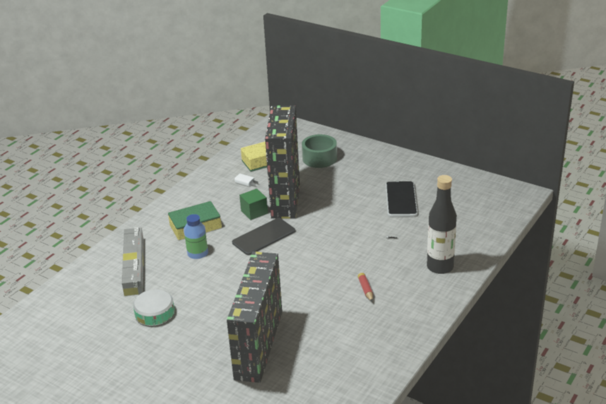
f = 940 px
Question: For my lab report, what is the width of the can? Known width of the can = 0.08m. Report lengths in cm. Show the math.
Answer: True span ≈ 8.0 cm, as given
No estimate is needed, so the answer is 8.0 cm.
